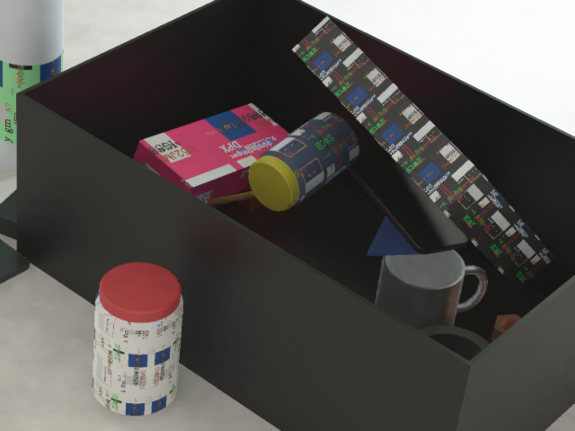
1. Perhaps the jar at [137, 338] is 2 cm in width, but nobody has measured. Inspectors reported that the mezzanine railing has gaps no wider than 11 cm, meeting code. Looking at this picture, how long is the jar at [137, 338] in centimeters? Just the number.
16
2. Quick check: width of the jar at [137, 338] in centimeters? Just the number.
9
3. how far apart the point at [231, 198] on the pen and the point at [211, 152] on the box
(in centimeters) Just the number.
6
